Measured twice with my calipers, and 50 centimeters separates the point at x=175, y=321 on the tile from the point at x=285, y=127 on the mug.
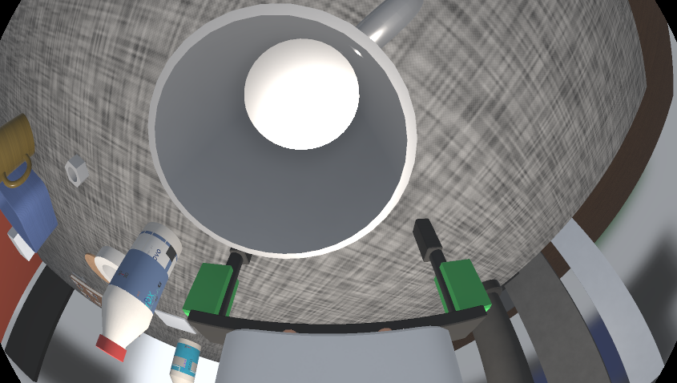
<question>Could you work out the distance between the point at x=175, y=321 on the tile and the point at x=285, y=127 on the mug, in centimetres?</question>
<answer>50 centimeters.</answer>
